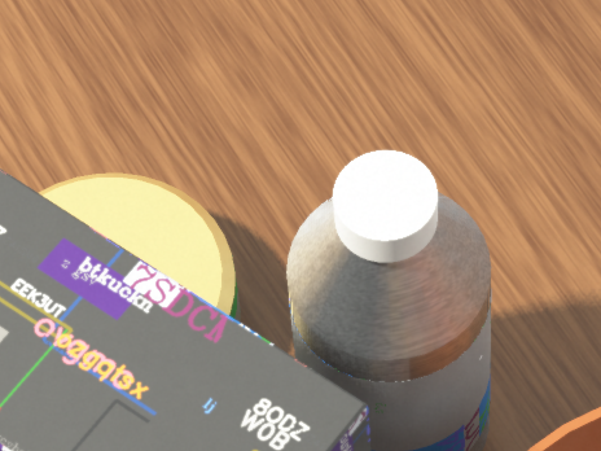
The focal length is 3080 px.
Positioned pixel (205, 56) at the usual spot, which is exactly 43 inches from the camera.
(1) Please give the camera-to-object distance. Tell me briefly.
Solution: Measured from the camera, pixel (205, 56) is 43 inches away.
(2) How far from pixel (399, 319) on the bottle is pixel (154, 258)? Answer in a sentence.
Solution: The 3D distance between pixel (399, 319) on the bottle and pixel (154, 258) comes to 5 inches.
